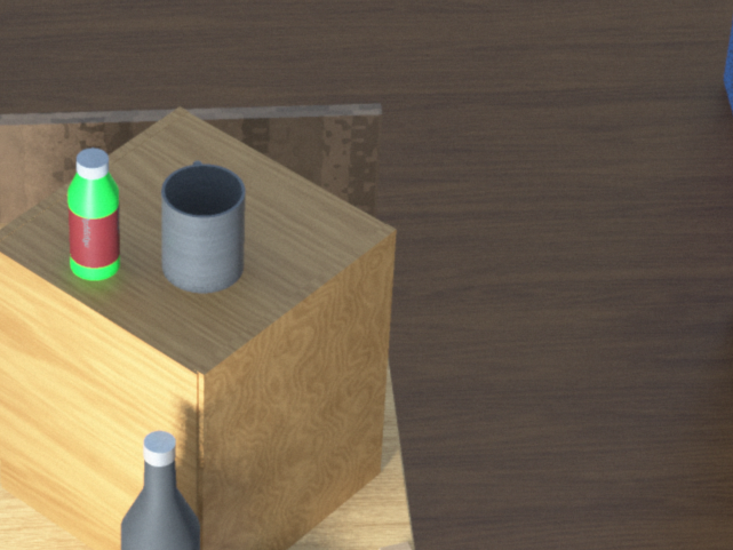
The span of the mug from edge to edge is 0.08 m.
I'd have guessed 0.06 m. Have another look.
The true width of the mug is 0.08 m.
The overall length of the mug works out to 0.12 m.
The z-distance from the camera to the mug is 2.8 m.
